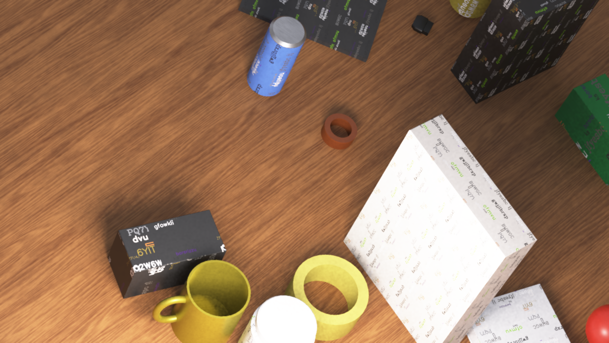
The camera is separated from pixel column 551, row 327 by 296 centimeters.
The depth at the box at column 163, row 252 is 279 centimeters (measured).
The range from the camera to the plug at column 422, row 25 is 318 centimeters.
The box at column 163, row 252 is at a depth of 279 centimeters.
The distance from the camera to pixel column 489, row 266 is 270 centimeters.
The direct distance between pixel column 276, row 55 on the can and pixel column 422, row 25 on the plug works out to 31 centimeters.
